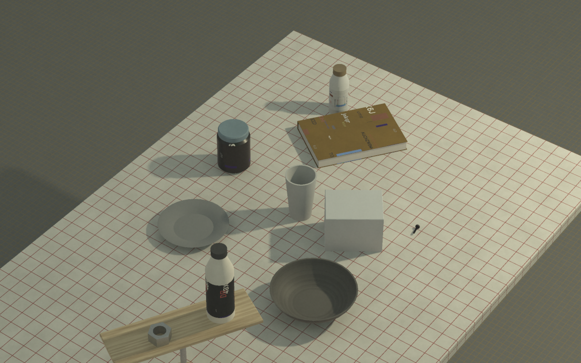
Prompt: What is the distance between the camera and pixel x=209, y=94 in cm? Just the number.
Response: 483

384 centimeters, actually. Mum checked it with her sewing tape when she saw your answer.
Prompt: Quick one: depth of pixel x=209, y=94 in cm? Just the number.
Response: 384

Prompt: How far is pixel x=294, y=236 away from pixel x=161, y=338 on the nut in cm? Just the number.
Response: 42

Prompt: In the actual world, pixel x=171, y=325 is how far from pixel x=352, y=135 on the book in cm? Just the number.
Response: 62

